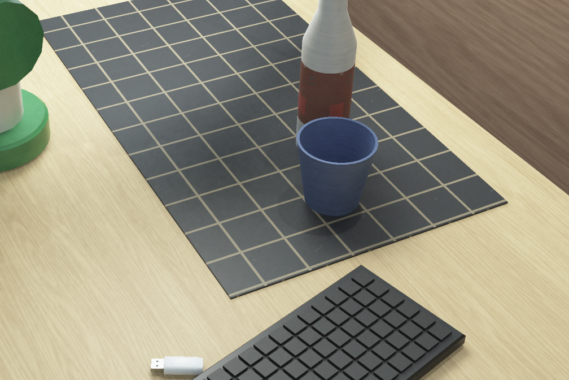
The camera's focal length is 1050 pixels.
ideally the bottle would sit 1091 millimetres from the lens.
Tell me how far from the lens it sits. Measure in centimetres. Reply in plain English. Somewhere near 113 cm.
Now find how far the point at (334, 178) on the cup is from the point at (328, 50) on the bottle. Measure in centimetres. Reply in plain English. ~14.3 cm
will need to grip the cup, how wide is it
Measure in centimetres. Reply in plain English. Around 7.6 cm, I'd say.
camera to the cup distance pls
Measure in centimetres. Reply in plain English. Approximately 108.9 cm.
